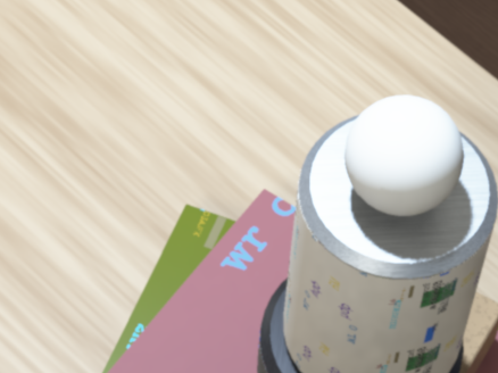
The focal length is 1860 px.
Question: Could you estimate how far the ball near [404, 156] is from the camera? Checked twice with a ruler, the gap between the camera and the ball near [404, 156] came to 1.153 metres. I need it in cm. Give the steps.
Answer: Depth: about 115.3 cm (as stated)
No estimate is needed, so the answer is 115.3 cm.
